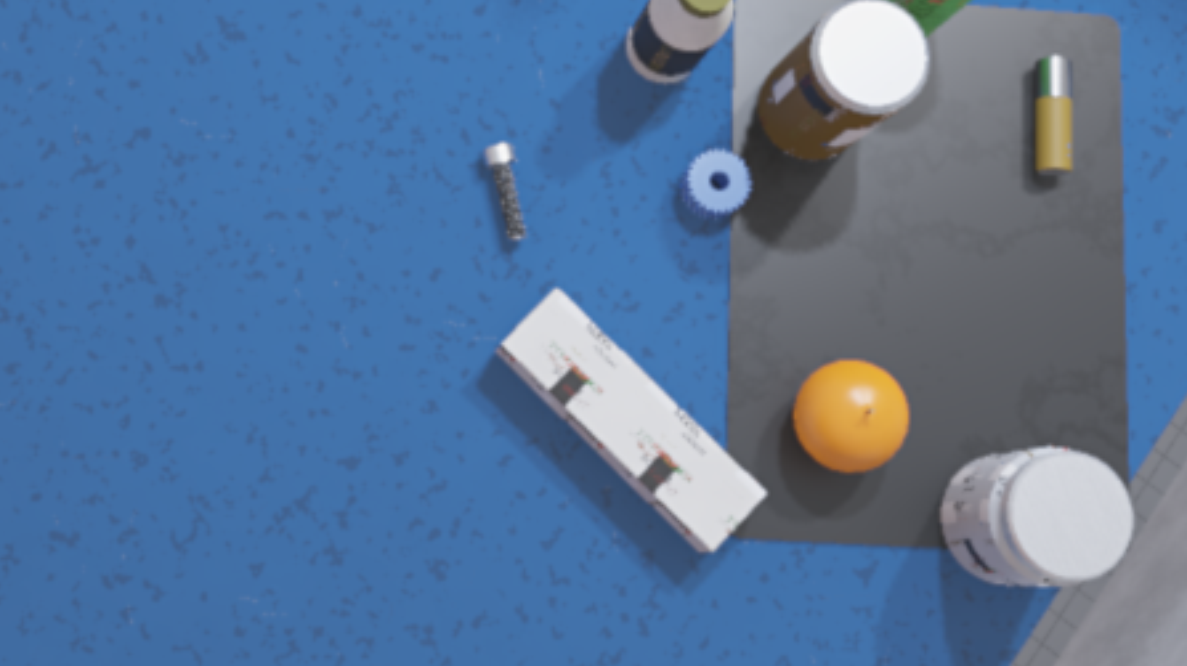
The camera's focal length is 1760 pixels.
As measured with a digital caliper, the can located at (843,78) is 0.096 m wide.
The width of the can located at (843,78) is 0.096 m.
